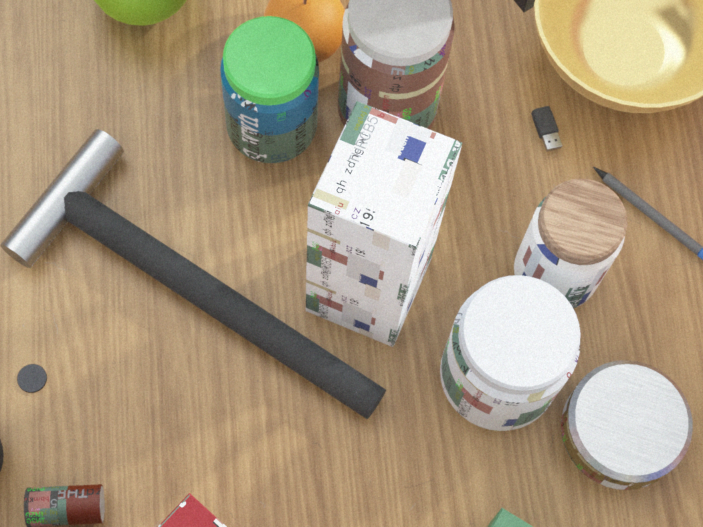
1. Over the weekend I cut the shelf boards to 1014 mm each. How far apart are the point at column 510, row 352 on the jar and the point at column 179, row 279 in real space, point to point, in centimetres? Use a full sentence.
A string stretched from the point at column 510, row 352 on the jar to the point at column 179, row 279 would measure 24.4 centimetres.
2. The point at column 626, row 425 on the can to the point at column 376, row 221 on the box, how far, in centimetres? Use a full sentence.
Measured in 3D, the distance from the point at column 626, row 425 on the can to the point at column 376, row 221 on the box is 25.5 centimetres.
